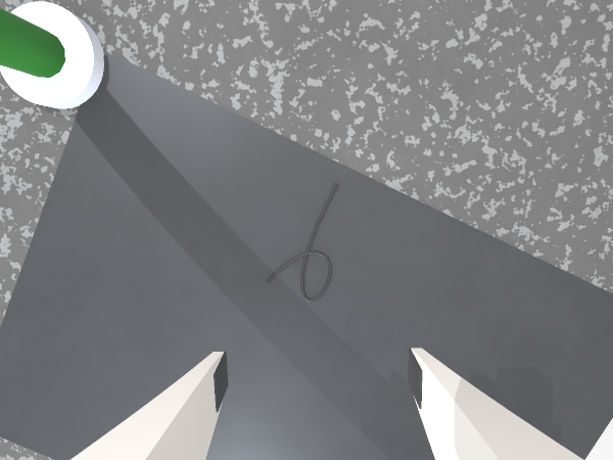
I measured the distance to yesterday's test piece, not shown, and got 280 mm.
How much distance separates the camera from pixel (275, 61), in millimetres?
362 mm
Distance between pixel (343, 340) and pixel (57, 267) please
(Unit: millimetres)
308 mm
